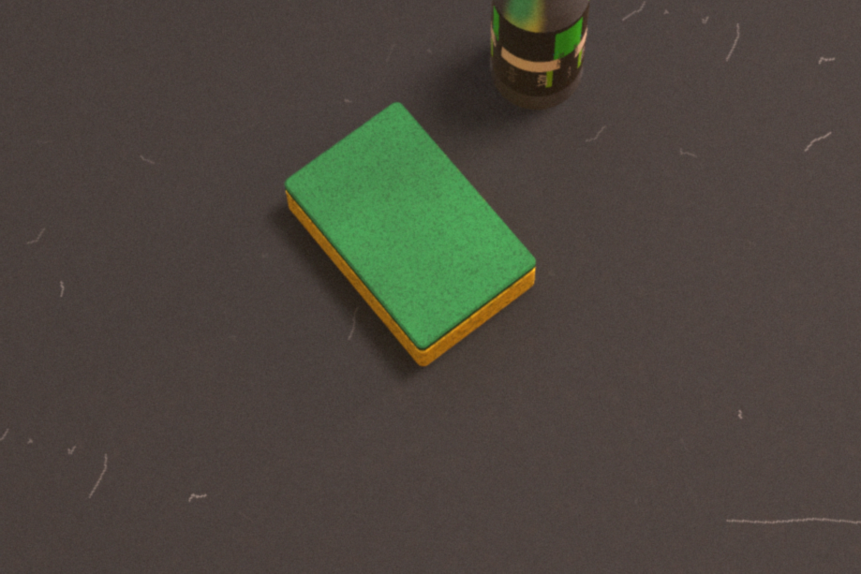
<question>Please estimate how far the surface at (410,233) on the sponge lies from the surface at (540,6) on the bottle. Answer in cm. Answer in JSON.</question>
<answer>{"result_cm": 12.3}</answer>
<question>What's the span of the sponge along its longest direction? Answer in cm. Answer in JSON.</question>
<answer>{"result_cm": 10.8}</answer>
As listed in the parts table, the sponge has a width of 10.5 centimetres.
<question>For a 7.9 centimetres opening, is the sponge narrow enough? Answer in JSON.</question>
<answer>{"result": false}</answer>
